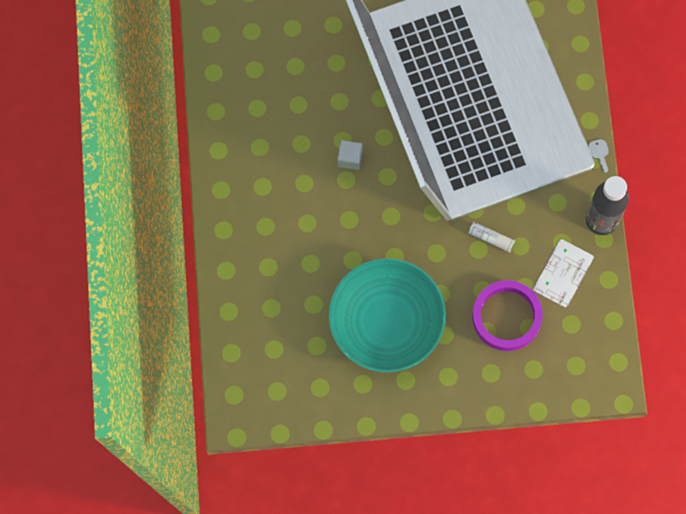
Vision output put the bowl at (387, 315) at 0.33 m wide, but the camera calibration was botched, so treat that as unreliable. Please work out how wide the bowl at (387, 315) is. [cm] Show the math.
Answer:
Depth ≈ 226.8 cm
Endpoints: (329, 315), (445, 315)
Span in the image = 445 - 329 = 116 px
Focal length ≈ 1630 px
Real span = depth * span in the image / focal length = 226.8 * 116 / 1630 = 16.1 cm
